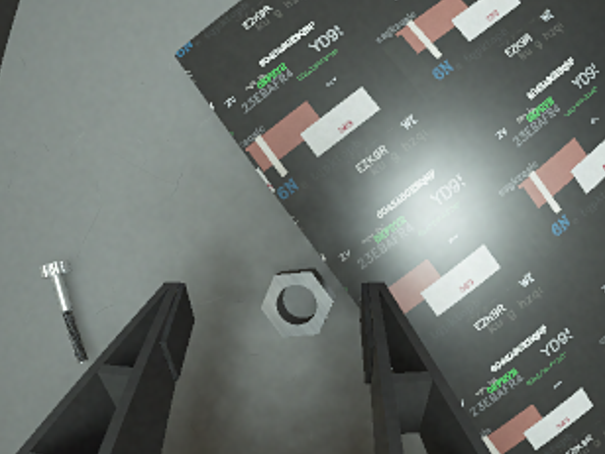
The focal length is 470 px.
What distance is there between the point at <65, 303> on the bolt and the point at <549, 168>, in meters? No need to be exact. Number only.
0.17
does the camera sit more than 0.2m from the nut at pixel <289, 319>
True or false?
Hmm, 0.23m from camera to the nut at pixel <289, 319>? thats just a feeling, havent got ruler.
false
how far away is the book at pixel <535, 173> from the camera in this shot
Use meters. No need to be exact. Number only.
0.12
